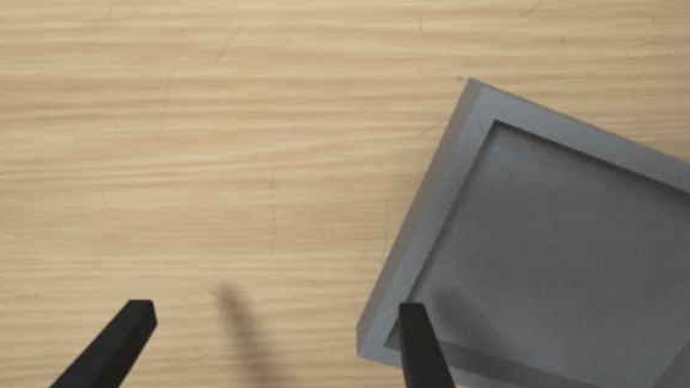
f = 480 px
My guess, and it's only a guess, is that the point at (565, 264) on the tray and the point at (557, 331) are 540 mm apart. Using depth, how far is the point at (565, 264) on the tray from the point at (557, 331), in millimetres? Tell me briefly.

Roughly 30 mm.

